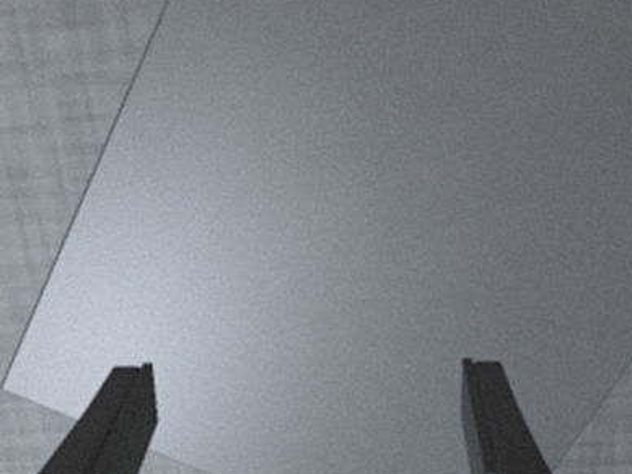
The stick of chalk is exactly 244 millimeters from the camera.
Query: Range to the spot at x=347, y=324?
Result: Roughly 242 millimeters from the viewpoint.
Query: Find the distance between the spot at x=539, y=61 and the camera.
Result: The depth is 214 millimeters.
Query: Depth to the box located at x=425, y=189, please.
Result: Somewhere near 227 millimeters.
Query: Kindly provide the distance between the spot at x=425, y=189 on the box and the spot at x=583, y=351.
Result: My estimate is 60 millimeters.
